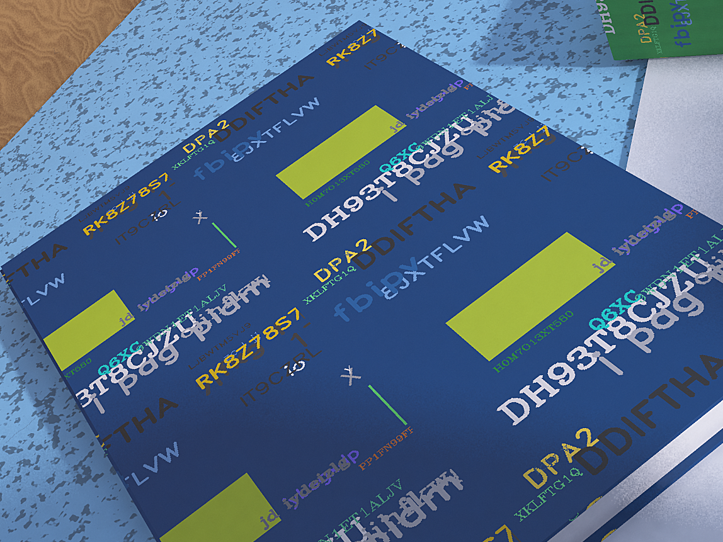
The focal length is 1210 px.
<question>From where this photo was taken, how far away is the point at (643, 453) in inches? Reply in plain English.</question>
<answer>In camera coordinates, the point at (643, 453) has a depth of 9 inches.</answer>
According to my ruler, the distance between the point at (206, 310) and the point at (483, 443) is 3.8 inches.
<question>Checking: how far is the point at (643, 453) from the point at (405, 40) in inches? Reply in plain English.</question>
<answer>The distance from the point at (643, 453) to the point at (405, 40) is 8.1 inches.</answer>
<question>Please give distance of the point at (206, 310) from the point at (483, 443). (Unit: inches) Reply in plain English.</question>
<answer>From the point at (206, 310) to the point at (483, 443) it is 3.8 inches.</answer>
